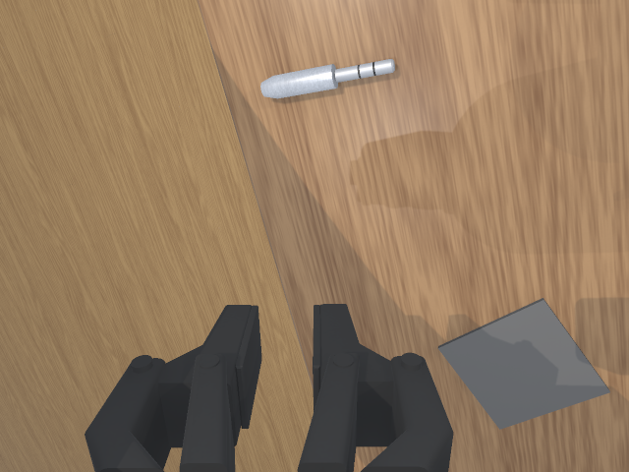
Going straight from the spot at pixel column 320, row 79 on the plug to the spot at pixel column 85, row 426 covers 2026 millimeters.
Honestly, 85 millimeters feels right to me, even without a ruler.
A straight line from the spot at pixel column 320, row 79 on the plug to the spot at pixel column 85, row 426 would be 2026 millimeters long.
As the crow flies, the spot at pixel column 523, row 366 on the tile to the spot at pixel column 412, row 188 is 120 millimeters.
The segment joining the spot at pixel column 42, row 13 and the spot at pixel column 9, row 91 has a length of 283 millimeters.
